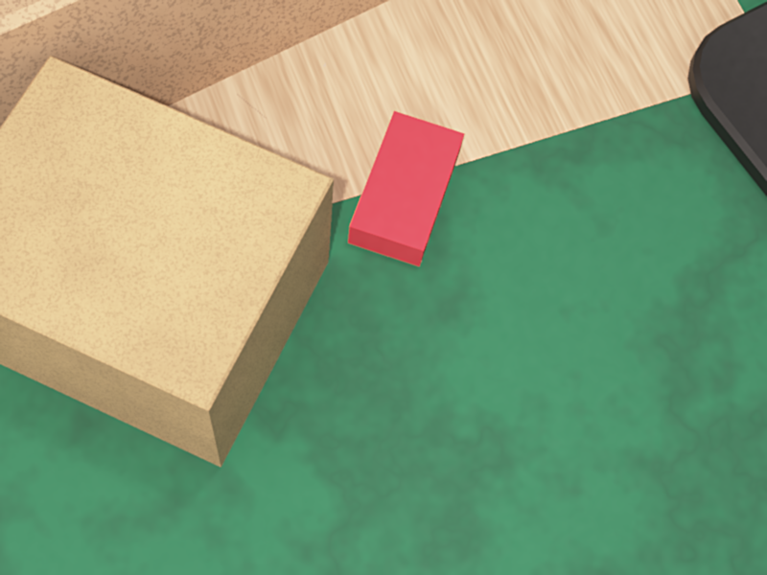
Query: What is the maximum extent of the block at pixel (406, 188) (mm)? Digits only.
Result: 49
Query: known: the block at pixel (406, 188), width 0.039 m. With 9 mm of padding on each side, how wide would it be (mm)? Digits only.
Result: 57
